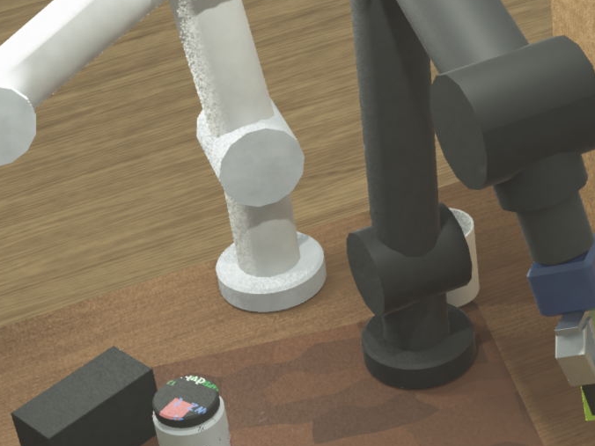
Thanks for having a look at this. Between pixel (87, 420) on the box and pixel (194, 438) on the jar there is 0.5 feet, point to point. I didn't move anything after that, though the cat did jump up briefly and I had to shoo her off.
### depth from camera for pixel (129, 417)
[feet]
6.4

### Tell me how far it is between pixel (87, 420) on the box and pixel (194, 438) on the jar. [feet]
0.5

